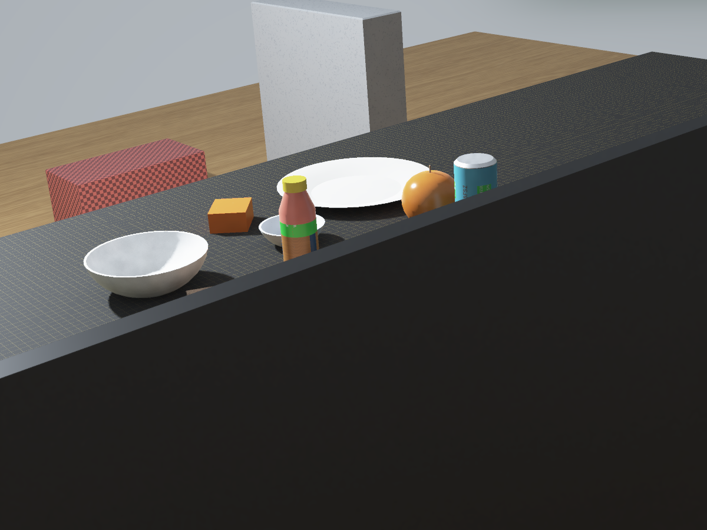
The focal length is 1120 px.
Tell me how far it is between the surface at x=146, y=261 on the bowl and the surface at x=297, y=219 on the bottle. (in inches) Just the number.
9.1

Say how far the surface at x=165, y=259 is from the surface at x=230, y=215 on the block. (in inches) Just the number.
5.8

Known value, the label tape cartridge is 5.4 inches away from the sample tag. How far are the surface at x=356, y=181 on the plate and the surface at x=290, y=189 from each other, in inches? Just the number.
15.5

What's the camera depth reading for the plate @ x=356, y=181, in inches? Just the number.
68.8

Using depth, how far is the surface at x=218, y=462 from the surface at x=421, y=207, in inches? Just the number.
34.4

